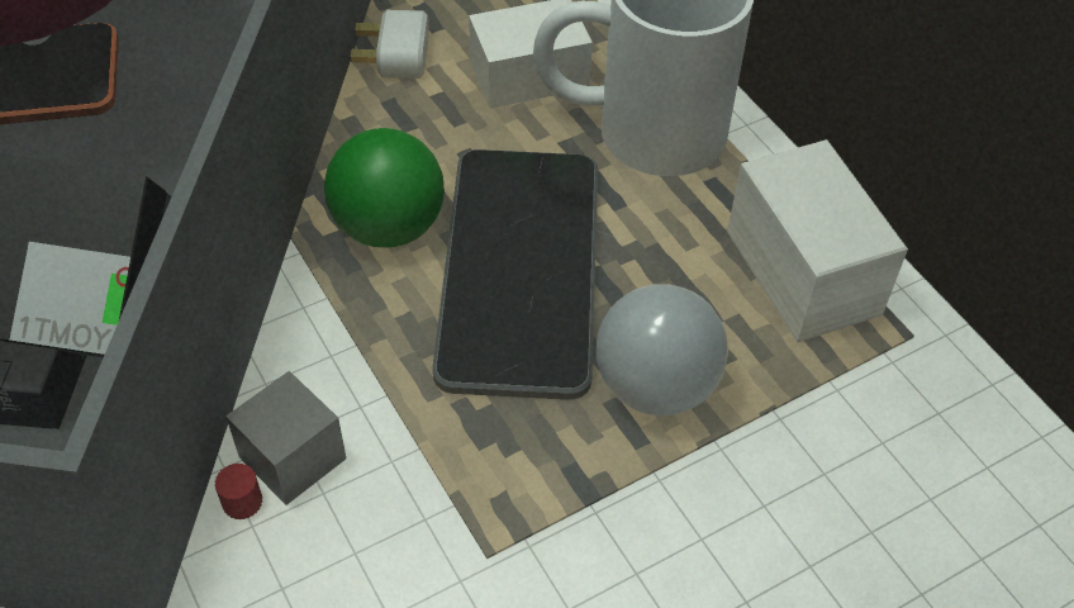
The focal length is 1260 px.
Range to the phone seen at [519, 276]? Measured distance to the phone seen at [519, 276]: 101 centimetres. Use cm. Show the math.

Distance = 101.0 cm (from the question)
Answer: 101.0 cm
